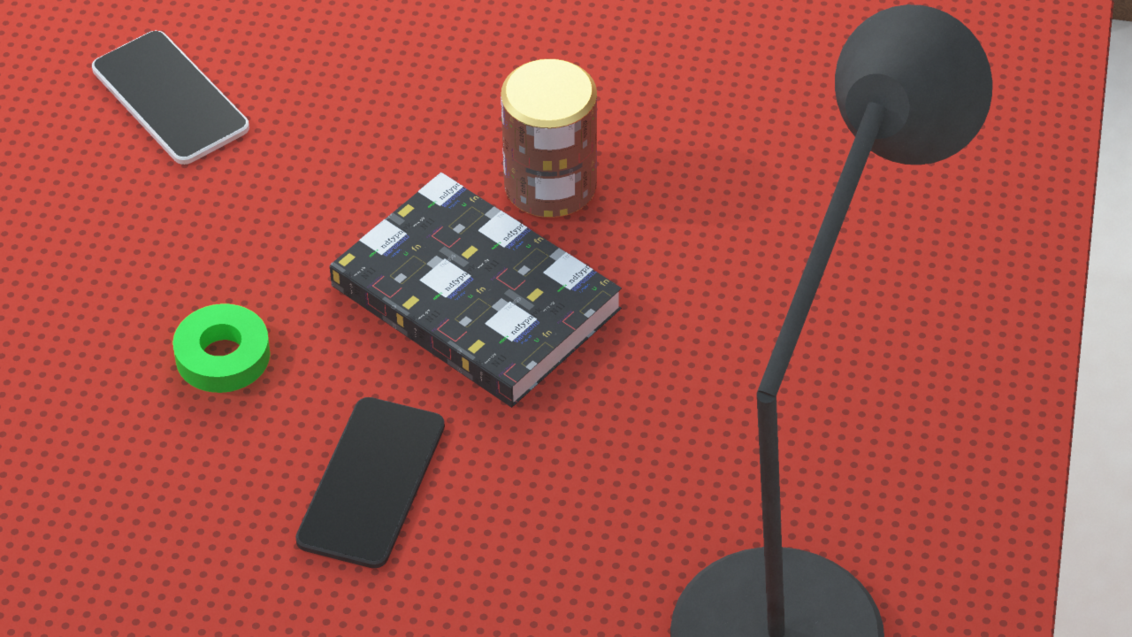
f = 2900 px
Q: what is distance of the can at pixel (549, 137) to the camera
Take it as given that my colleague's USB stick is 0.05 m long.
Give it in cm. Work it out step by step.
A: Actual size ≈ 7.3 cm
Edges: (502, 138), (596, 138)
Size in pixels = 596 - 502 = 94 px
Depth = focal length · actual size / size in pixels = 2900 · 7.3 / 94 = 225.2 cm
